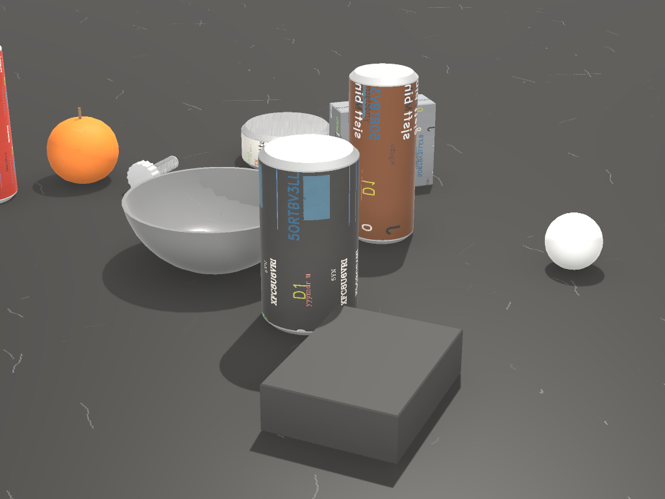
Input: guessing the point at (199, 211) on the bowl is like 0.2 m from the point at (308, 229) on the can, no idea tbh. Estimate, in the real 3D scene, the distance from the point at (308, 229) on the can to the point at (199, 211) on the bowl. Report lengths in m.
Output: 0.21
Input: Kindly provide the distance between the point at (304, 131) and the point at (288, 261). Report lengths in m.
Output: 0.34
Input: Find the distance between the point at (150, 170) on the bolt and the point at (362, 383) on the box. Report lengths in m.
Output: 0.41
